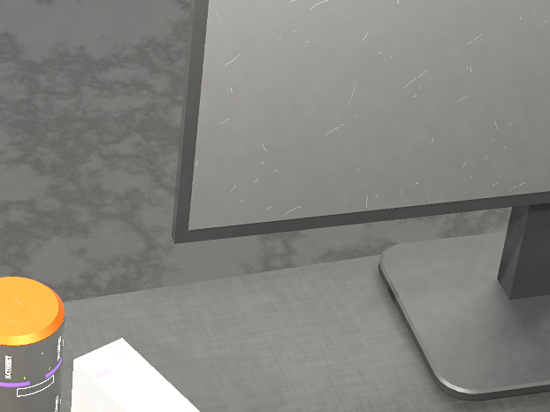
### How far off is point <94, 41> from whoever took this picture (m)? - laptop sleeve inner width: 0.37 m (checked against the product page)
3.43

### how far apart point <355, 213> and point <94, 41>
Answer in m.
2.03

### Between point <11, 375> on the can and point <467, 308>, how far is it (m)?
0.38

